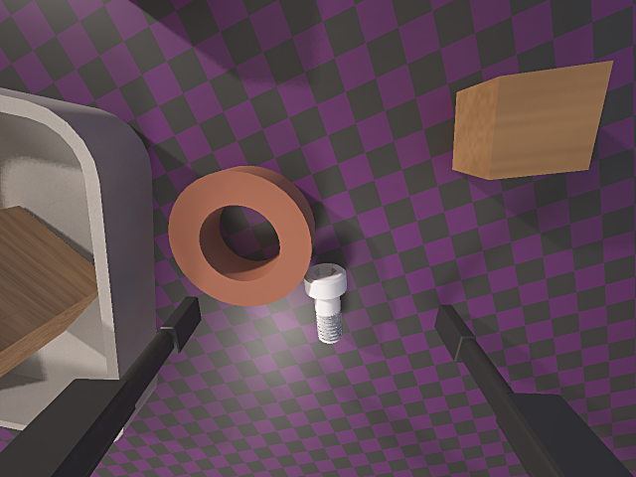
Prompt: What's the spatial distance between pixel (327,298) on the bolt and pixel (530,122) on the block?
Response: About 8.8 centimetres.

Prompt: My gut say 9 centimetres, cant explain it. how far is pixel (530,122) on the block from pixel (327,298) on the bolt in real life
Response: About 8.8 centimetres.

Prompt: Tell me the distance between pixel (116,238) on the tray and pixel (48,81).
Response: About 6.8 centimetres.

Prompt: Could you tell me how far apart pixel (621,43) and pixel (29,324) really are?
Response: About 22.9 centimetres.

